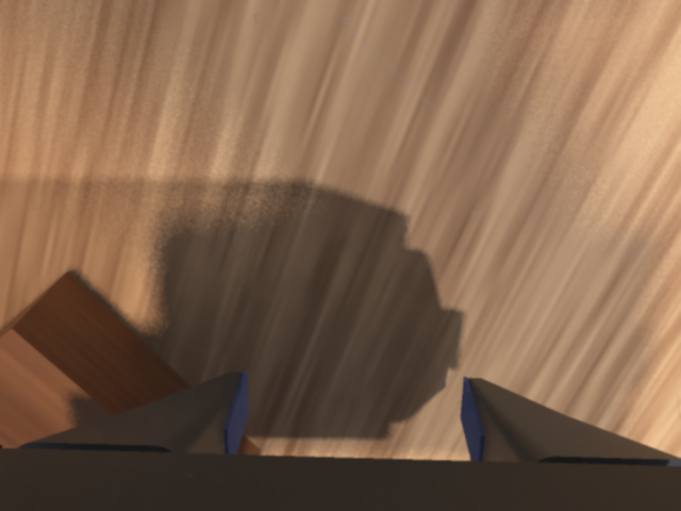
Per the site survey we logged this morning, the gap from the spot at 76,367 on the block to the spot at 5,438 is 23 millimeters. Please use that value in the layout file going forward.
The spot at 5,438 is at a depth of 141 millimeters.
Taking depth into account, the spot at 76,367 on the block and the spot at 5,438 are 23 millimeters apart.
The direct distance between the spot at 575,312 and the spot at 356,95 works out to 75 millimeters.
